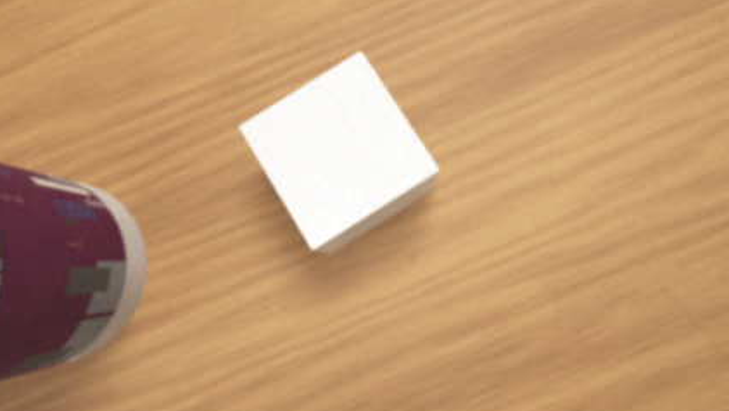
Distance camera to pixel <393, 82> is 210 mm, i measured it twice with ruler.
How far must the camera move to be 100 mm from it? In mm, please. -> 110 mm.
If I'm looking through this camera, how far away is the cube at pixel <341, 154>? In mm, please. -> Approx. 167 mm.
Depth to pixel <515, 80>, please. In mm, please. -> Approx. 207 mm.
